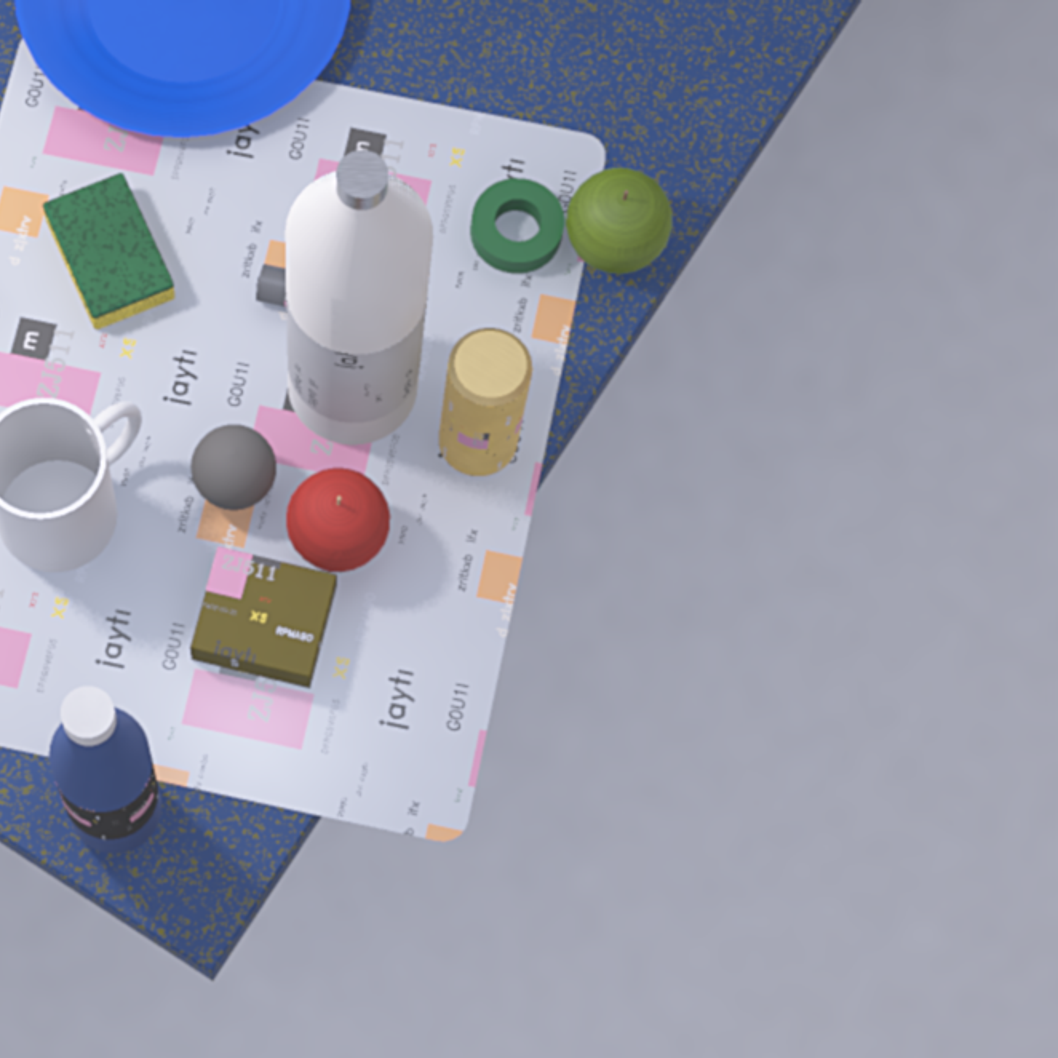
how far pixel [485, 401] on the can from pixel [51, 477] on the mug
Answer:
~0.31 m
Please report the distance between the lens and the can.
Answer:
~1.66 m
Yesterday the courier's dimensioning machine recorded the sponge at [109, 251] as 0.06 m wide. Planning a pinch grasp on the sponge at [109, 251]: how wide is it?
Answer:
0.06 m
